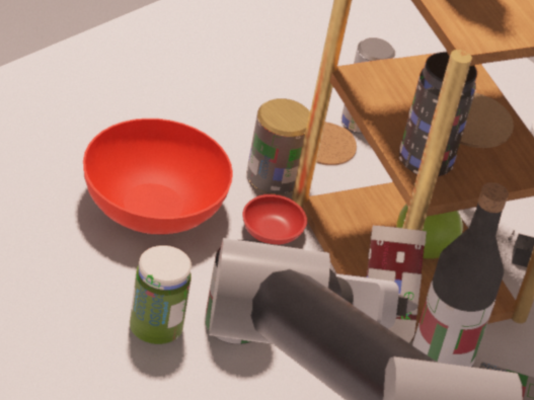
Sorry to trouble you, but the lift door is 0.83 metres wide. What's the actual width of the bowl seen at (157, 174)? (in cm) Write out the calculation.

Distance from the camera ~ 209.8 cm
Opposite edges: (84, 175), (232, 175)
Size in the image = 232 - 84 = 148 px
Focal length ~ 1660 px
Physical size = distance from the camera * size in the image / focal length = 209.8 * 148 / 1660 = 18.7 cm
